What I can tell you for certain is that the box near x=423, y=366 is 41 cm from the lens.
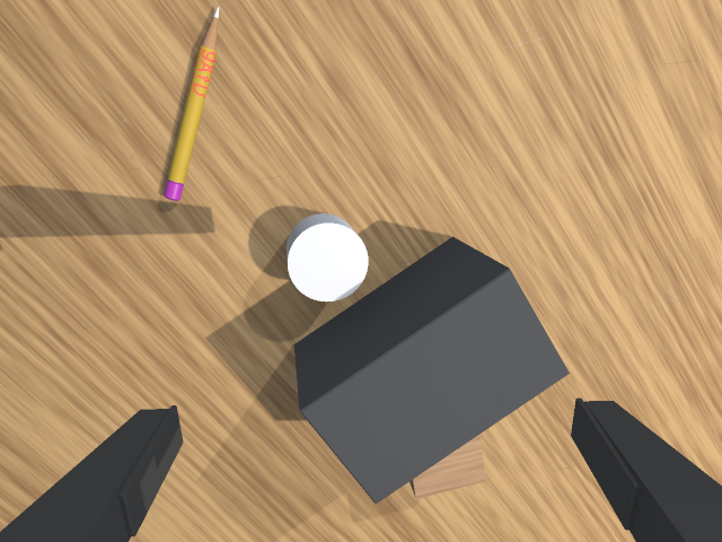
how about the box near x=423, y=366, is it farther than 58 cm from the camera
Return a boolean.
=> False
